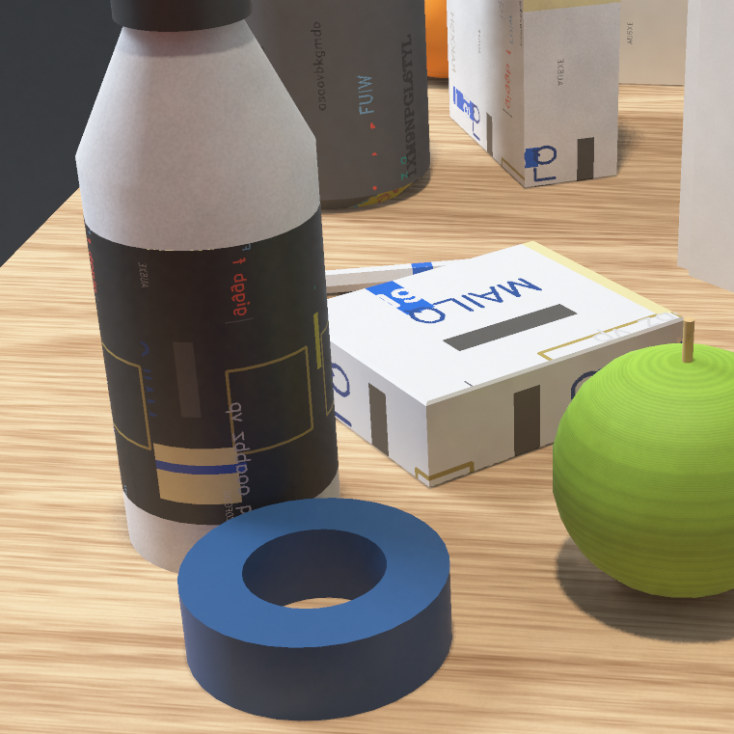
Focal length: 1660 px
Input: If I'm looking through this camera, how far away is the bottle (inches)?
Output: About 14.3 inches.
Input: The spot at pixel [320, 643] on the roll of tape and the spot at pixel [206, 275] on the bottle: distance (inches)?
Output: About 3.3 inches.
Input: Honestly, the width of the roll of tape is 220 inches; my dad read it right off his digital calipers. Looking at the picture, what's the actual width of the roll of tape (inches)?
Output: That 220 inches doesn't fit this picture. I'd estimate 2.3 inches.
